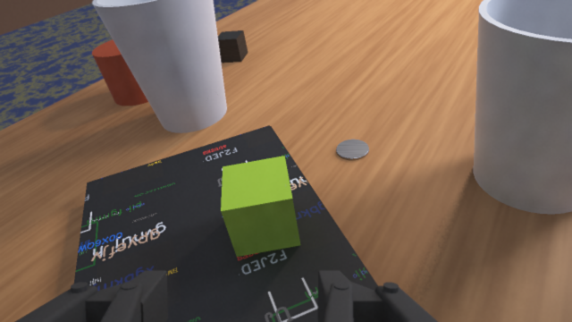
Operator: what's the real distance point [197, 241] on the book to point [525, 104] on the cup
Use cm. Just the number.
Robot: 16.6
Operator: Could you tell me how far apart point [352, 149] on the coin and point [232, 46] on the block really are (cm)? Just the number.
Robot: 21.6
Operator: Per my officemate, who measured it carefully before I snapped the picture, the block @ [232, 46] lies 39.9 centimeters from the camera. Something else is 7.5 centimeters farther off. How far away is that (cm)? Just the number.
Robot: 47.4
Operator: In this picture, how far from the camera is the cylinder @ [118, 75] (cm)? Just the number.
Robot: 33.9
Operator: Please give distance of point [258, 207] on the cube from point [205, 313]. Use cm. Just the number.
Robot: 5.1
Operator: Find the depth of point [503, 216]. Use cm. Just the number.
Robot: 19.2
